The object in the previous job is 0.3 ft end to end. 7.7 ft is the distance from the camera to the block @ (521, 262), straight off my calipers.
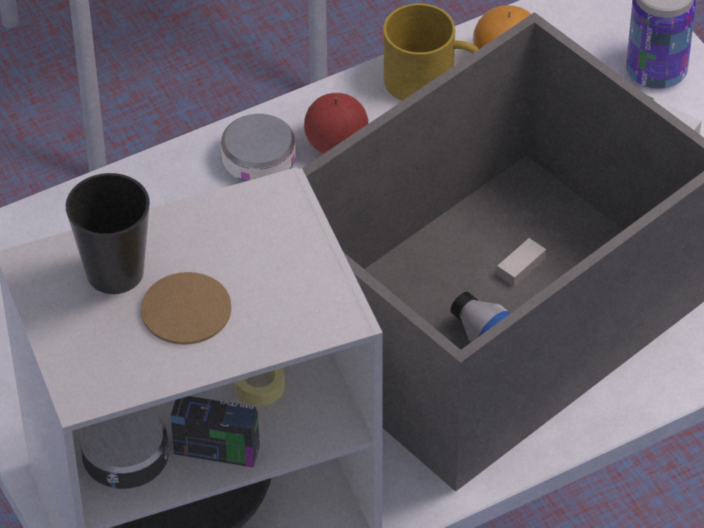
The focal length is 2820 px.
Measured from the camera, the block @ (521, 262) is 7.7 ft away.
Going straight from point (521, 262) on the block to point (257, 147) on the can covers 0.8 ft.
